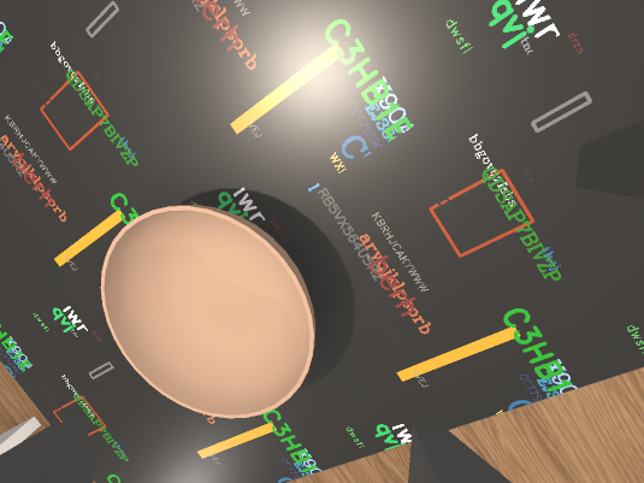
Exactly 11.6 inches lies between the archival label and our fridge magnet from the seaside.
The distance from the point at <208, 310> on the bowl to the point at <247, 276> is 2 inches.
